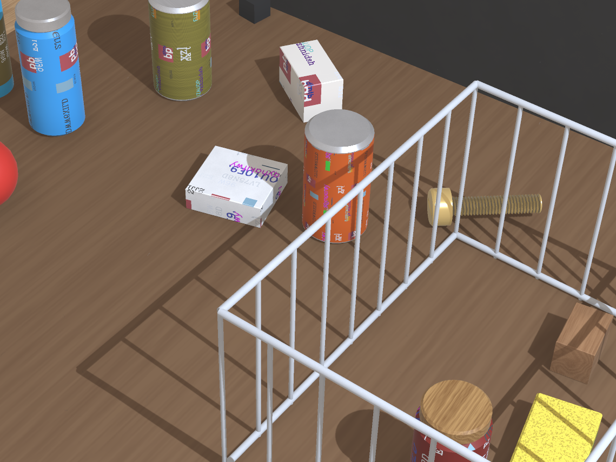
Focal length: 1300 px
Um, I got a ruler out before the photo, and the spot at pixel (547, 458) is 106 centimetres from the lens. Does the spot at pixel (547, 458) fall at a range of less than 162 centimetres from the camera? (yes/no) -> yes
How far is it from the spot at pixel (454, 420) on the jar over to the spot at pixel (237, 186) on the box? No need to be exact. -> 41 centimetres
